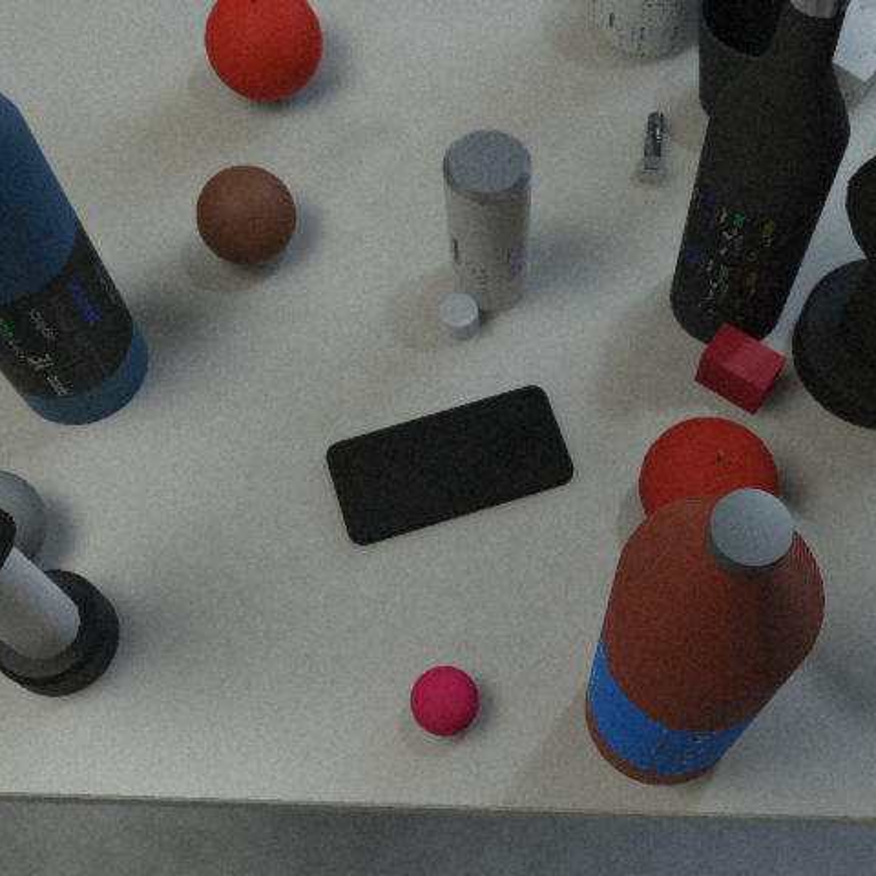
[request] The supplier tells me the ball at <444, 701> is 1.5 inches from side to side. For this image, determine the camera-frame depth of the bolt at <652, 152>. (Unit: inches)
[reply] Roughly 35 inches.
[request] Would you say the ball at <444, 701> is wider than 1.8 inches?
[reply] No.
